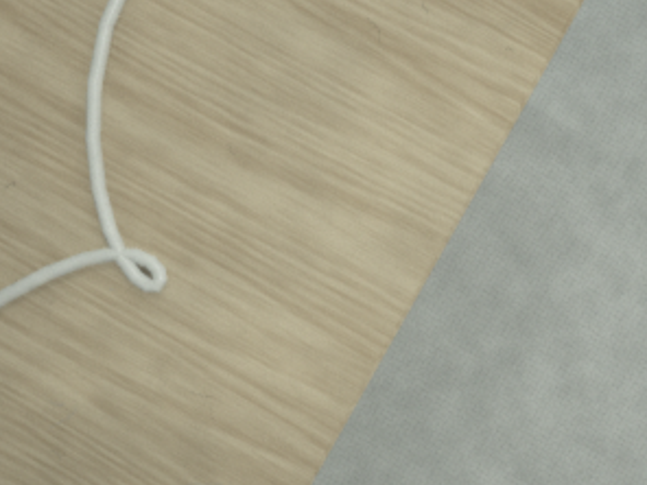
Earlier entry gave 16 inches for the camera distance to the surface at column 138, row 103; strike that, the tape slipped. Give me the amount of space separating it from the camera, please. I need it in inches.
12.5
